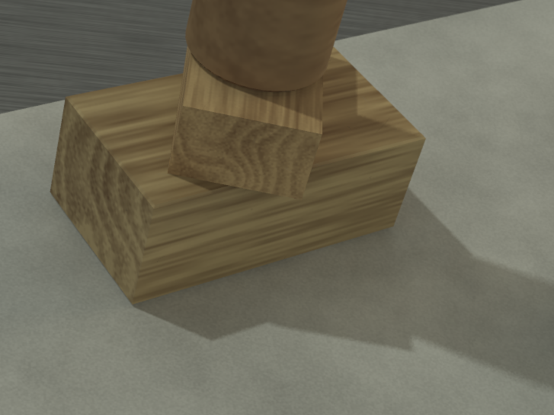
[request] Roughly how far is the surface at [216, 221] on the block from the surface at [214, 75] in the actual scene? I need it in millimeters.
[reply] about 36 millimeters
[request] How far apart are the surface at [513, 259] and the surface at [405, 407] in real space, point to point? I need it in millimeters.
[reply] about 72 millimeters
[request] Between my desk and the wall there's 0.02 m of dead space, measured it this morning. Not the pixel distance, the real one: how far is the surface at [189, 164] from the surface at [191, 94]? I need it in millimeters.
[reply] about 17 millimeters
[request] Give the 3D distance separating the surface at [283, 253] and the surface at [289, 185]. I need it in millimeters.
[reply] about 37 millimeters
